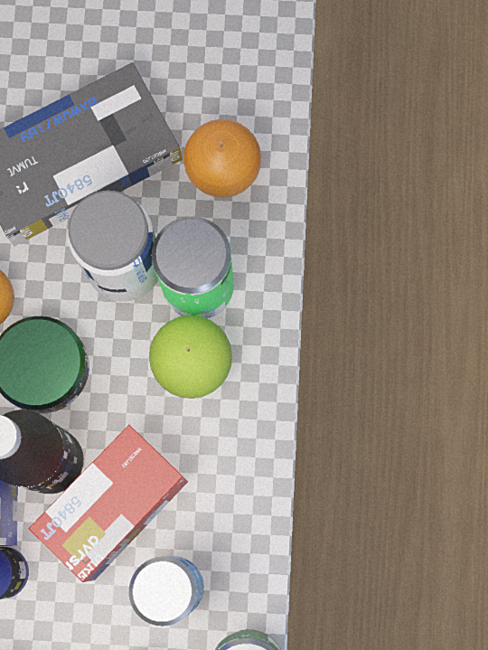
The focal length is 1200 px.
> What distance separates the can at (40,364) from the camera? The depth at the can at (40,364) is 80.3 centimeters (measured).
80.3 centimeters
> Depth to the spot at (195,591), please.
about 70.4 centimeters
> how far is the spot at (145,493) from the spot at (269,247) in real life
about 20 centimeters
